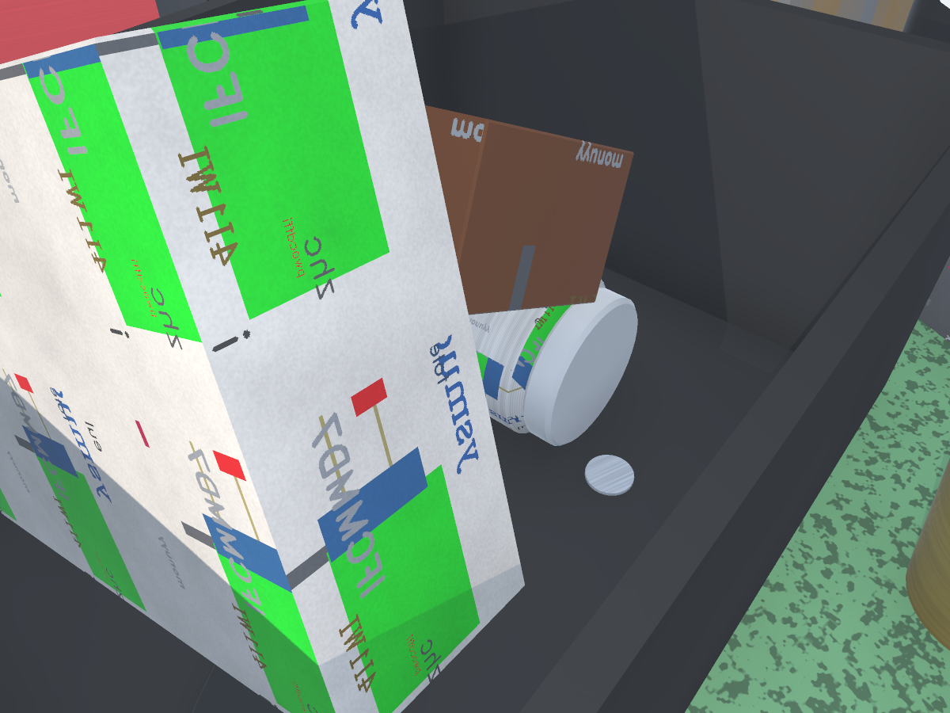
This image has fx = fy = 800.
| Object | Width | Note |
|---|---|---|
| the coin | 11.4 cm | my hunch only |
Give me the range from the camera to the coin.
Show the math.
Real size ≈ 2.2 cm
Edges: (585, 475), (633, 475)
Size in the image = 633 - 585 = 48 px
Depth = focal length × real size / size in the image = 800 × 2.2 / 48 = 36.7 cm
